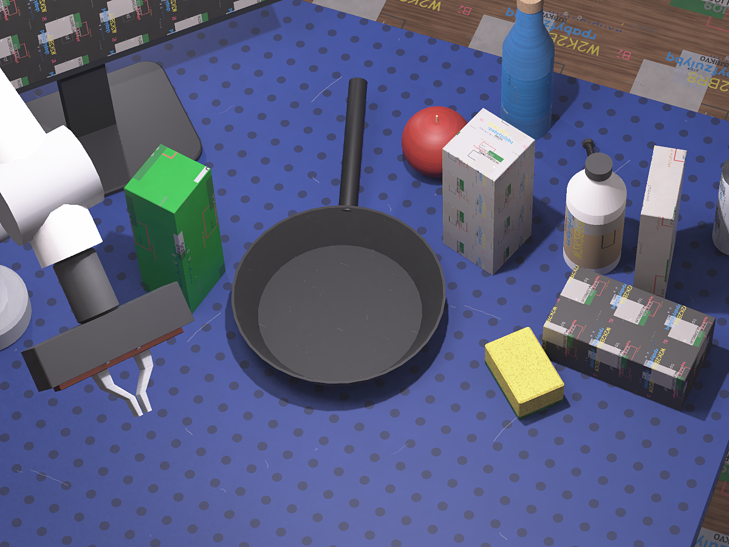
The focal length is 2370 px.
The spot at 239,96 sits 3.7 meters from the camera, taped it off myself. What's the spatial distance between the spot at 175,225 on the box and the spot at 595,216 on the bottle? 0.59 meters.
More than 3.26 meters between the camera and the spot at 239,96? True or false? True.
